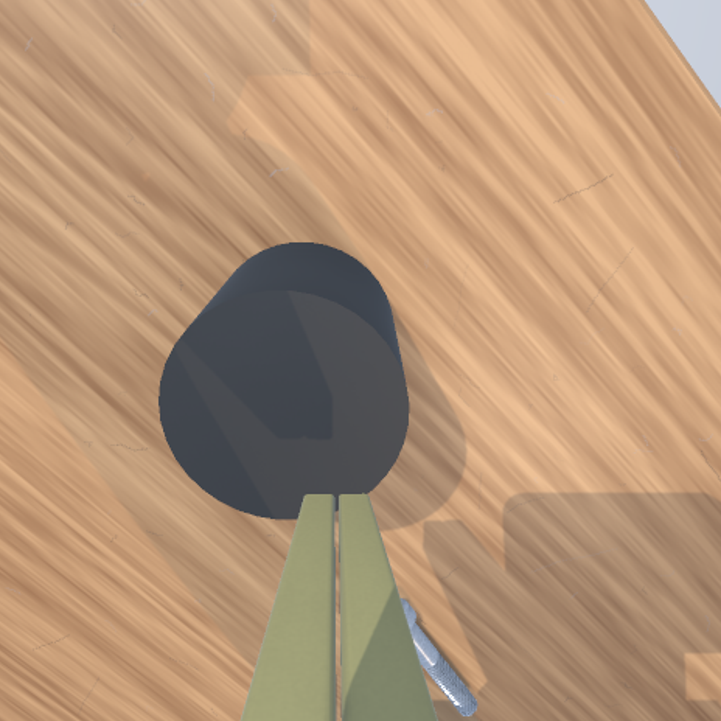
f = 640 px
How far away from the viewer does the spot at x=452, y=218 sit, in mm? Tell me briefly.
It's about 188 mm away.
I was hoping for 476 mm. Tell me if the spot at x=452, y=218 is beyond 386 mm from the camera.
no
